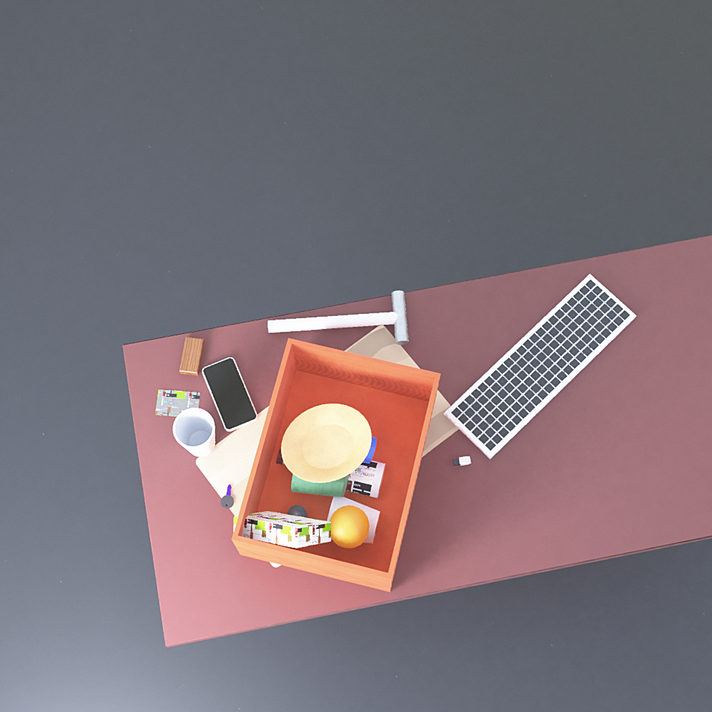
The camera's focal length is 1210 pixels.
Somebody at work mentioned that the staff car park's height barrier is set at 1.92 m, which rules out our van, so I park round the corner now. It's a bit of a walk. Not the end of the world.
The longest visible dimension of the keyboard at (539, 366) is 0.43 m.
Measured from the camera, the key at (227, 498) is 2.4 m away.
